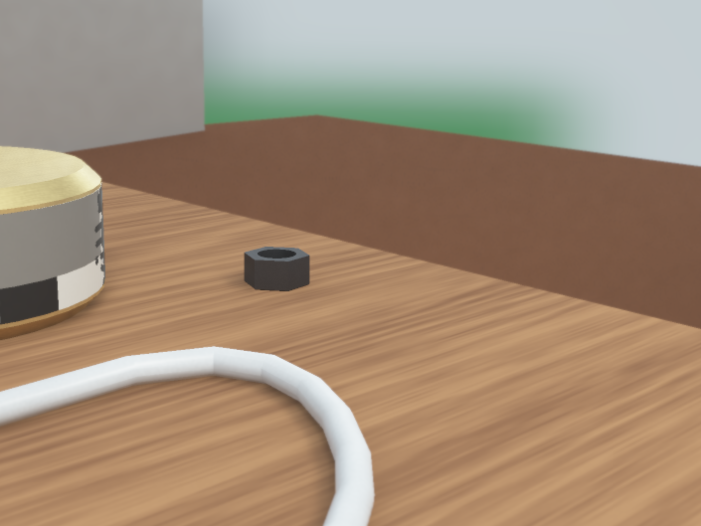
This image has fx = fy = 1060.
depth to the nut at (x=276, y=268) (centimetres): 28.6
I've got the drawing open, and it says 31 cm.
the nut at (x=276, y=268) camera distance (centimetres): 31
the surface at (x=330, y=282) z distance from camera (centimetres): 32.2
